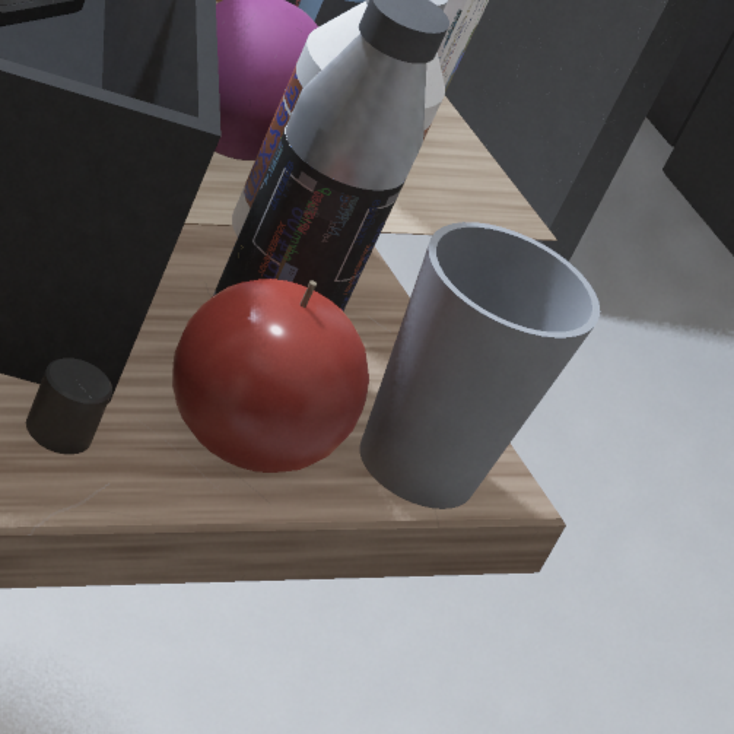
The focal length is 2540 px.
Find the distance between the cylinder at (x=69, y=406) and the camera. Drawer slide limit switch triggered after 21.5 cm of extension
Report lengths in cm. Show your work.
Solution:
Physical size ≈ 2.4 cm
Endpoints: (36, 393), (100, 418)
Size in pixels = √((100 − 36)² + (418 − 393)²) = 69 px
Distance from the camera = focal length × physical size / size in pixels = 2540 × 2.4 / 69 = 88.3 cm
